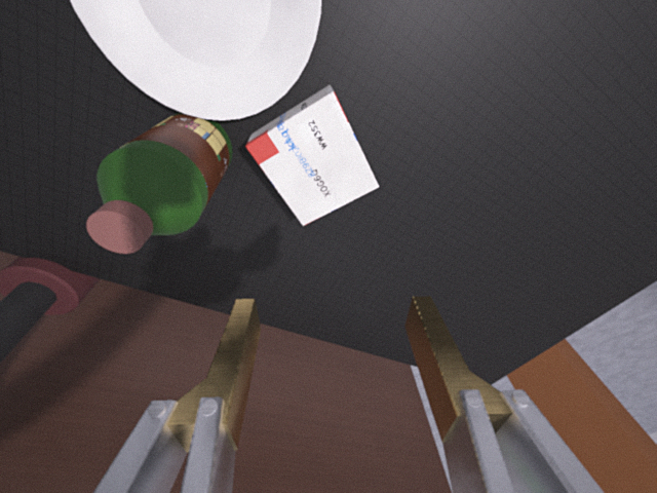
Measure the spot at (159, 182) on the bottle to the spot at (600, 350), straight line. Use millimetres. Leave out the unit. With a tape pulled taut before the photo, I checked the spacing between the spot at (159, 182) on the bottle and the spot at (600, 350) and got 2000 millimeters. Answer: 2000
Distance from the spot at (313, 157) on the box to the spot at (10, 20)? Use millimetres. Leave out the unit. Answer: 201
